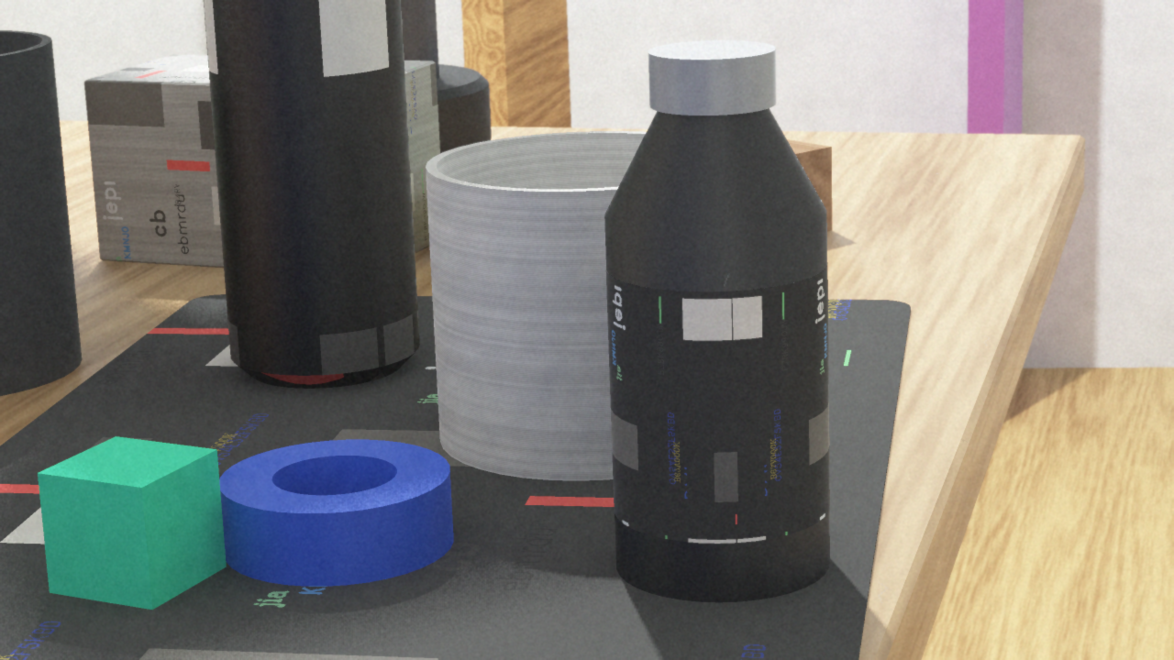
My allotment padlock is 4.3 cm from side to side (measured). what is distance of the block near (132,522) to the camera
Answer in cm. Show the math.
Real span ≈ 4.3 cm
Endpoints: (44, 530), (221, 516)
Span in pixels = sqrt((221 - 44)^2 + (530 - 516)^2) = 178 px
Focal length ≈ 2380 px
Depth = focal length * real span / span in pixels = 2380 * 4.3 / 178 = 57.5 cm
